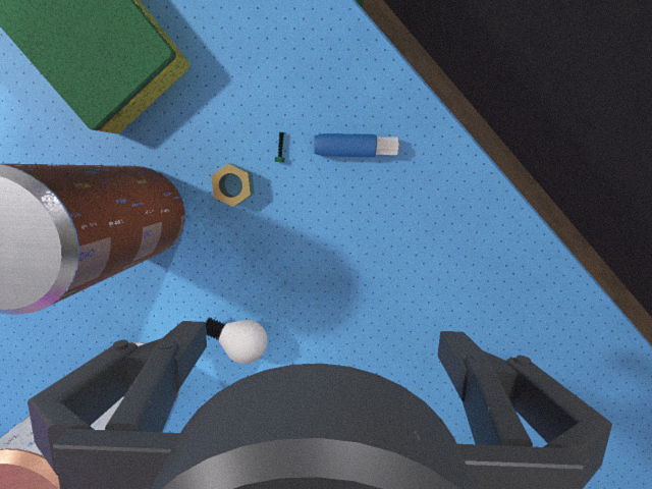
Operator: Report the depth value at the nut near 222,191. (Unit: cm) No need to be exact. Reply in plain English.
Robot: 26 centimetres or so.
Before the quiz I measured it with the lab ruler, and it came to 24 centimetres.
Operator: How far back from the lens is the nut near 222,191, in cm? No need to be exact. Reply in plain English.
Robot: The camera is 24 centimetres from the nut near 222,191.
